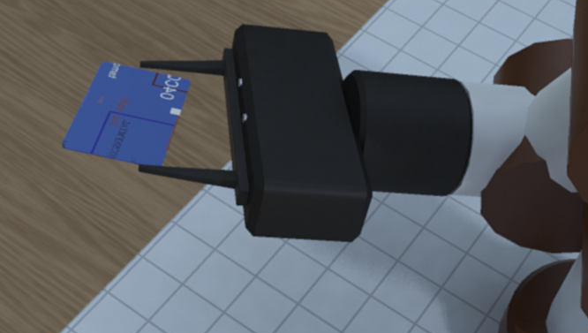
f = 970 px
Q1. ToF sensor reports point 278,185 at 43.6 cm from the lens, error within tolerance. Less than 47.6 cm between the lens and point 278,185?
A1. yes

